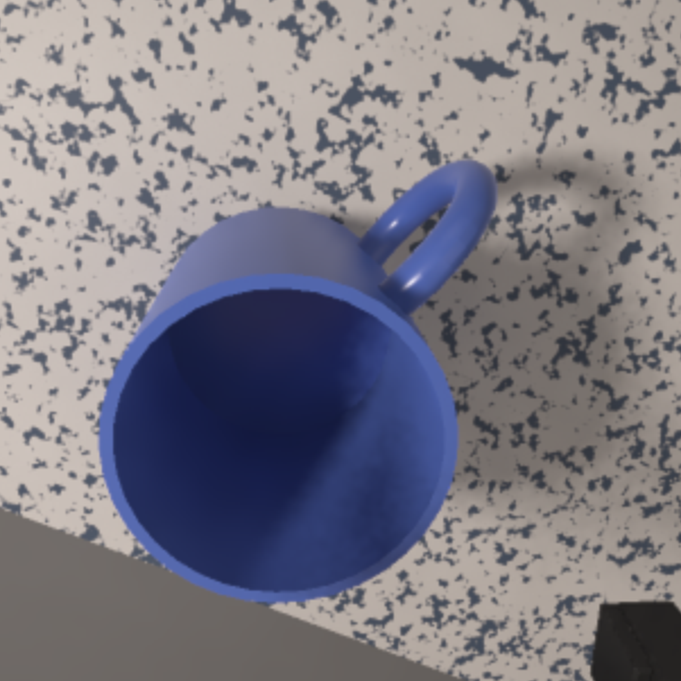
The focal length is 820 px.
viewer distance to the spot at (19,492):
284 mm
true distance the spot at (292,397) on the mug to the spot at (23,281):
94 mm
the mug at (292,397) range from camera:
276 mm
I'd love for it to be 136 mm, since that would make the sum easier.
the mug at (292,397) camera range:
276 mm
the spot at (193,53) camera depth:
249 mm
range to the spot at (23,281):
264 mm
